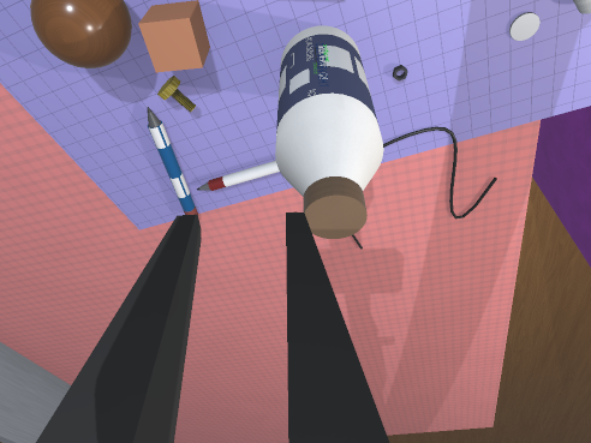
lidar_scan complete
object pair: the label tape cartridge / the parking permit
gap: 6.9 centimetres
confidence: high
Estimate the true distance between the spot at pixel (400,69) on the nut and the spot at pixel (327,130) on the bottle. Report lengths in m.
0.133 meters
